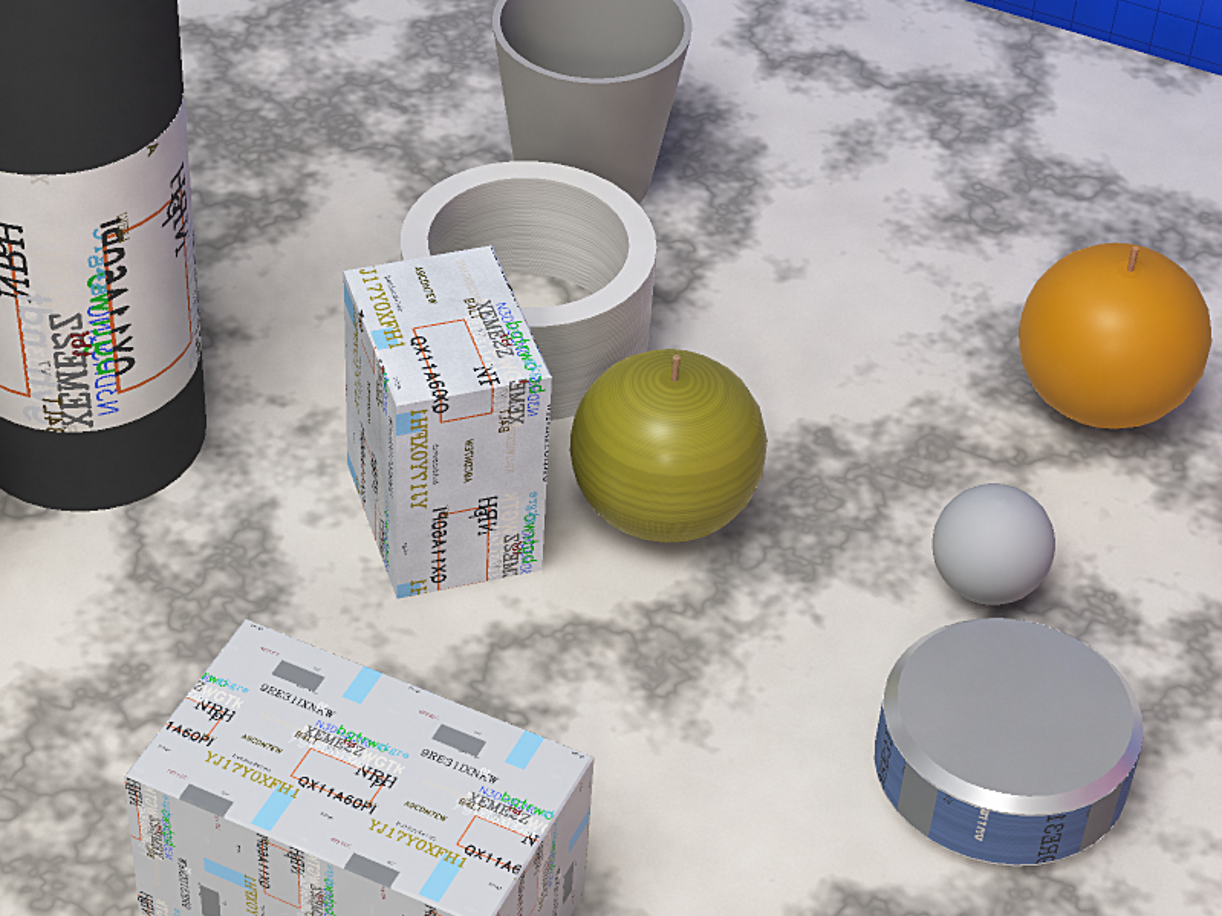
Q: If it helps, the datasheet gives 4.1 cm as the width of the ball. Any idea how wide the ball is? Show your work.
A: Real span: about 4.1 cm (as stated)
So the width is 4.1 cm.
